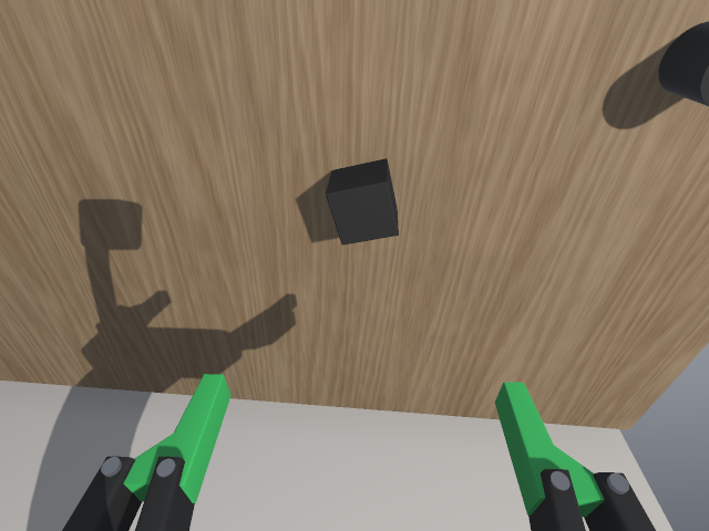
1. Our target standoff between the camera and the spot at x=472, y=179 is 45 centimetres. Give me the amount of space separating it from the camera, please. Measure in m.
0.243 meters
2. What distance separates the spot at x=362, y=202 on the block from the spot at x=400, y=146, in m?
0.048 meters
